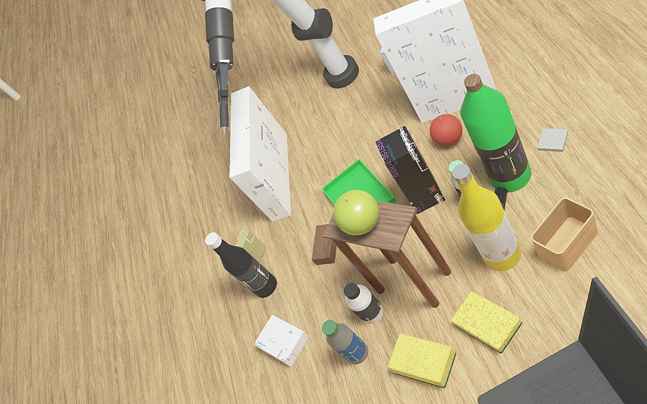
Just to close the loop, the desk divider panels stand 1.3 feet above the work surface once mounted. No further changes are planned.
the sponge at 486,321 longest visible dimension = 0.4 feet
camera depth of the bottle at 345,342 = 4.2 feet
